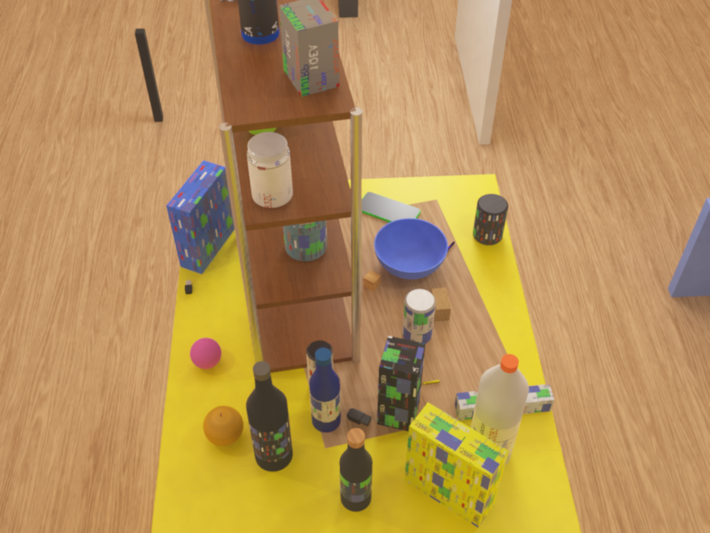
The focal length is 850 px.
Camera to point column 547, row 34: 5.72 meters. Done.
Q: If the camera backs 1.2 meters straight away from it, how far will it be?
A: 6.92 meters
